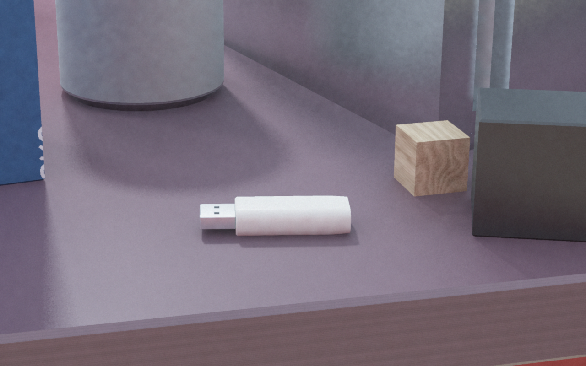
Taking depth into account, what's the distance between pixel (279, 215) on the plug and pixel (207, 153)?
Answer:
89 millimetres.
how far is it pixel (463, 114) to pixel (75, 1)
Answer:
172 millimetres.
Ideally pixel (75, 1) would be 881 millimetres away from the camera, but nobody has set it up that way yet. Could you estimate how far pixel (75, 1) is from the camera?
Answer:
554 millimetres.
